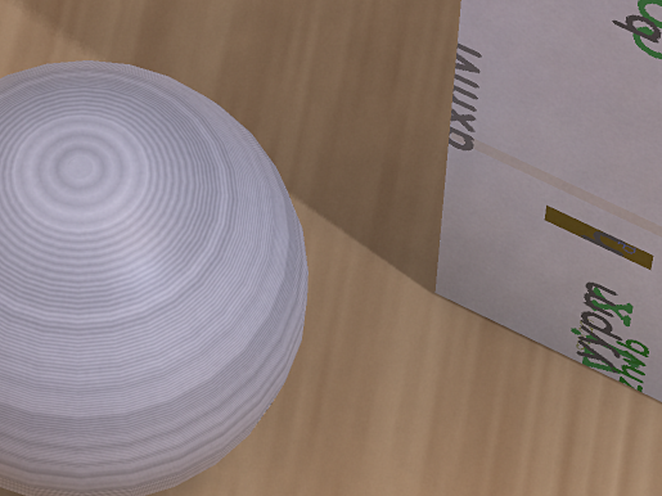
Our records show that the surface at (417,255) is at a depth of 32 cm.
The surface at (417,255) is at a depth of 32 cm.
